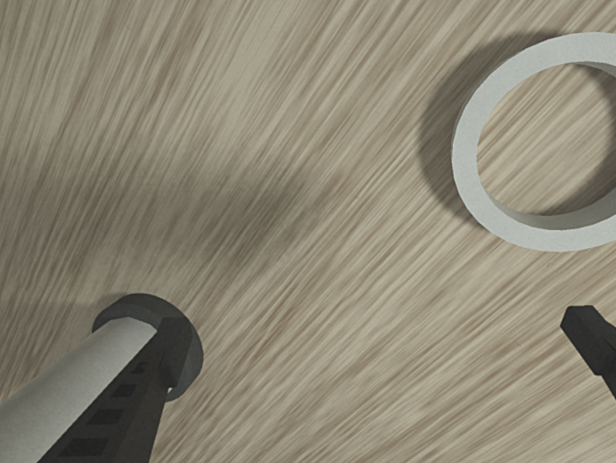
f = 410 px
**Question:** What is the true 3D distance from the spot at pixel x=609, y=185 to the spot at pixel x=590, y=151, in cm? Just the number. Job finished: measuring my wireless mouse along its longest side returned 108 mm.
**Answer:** 2

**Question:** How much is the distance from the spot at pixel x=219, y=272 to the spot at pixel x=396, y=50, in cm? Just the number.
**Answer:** 18.3

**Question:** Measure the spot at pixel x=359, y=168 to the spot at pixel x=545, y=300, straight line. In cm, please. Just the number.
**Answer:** 13.1

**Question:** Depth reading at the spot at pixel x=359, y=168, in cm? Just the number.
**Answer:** 24

